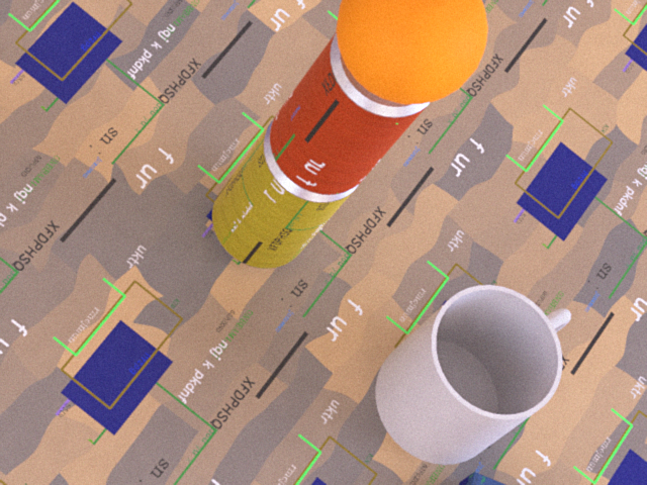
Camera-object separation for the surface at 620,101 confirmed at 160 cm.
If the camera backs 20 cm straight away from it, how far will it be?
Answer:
Going by the figure you gave, it's 180 cm.
